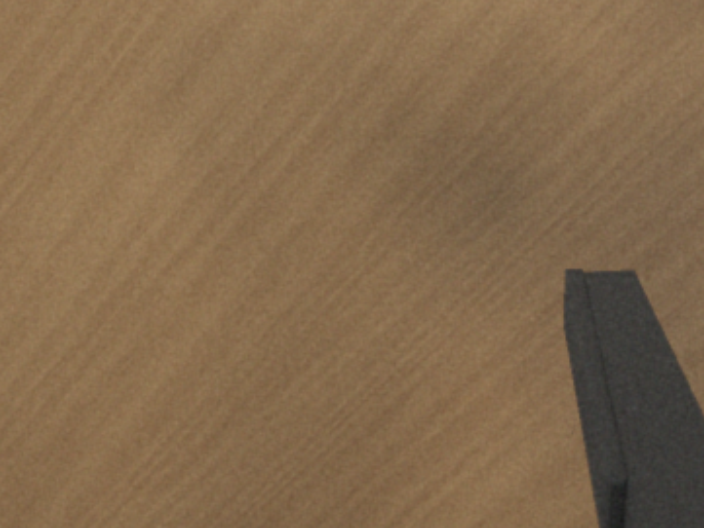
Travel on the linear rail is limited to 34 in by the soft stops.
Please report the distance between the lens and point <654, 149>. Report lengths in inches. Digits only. 11
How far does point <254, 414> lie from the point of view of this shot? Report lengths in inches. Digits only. 14
